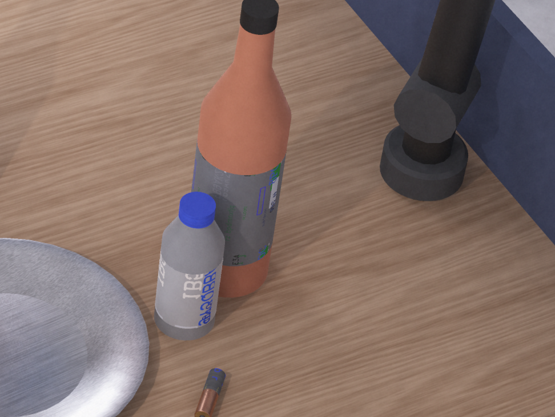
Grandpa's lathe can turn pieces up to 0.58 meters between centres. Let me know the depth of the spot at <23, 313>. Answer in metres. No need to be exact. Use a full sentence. The depth of the spot at <23, 313> is 2 meters.
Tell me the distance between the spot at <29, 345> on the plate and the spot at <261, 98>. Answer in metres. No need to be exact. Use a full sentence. Between the spot at <29, 345> on the plate and the spot at <261, 98>, the distance is 0.3 meters.
